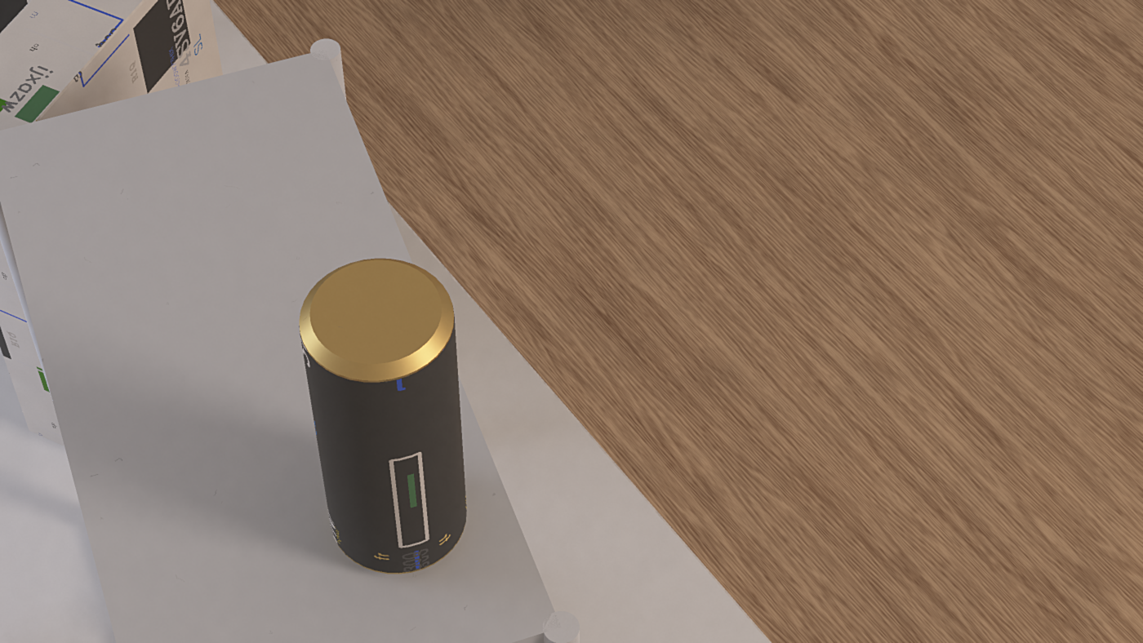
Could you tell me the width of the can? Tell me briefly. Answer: 5.2 centimeters
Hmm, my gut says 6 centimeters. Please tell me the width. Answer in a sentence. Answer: I'd estimate 5.2 centimeters.
